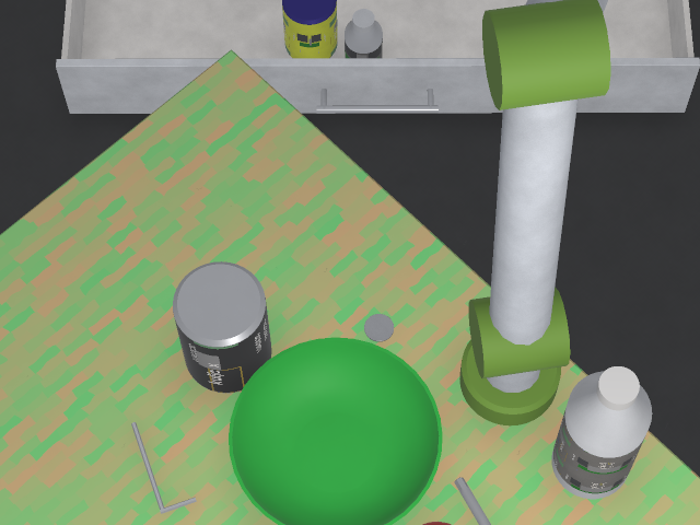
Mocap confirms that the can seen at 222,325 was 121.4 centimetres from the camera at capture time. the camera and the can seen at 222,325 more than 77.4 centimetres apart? Yep
